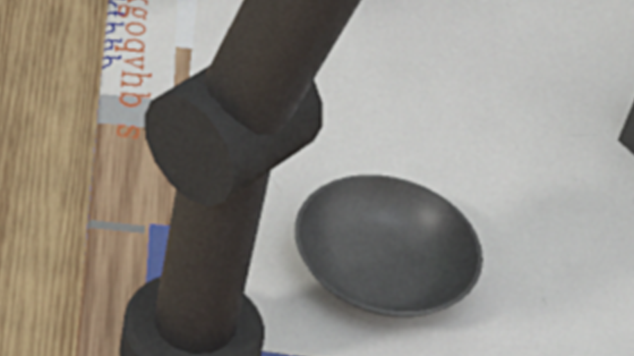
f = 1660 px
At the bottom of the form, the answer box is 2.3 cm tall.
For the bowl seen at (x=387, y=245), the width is 11.3 cm.
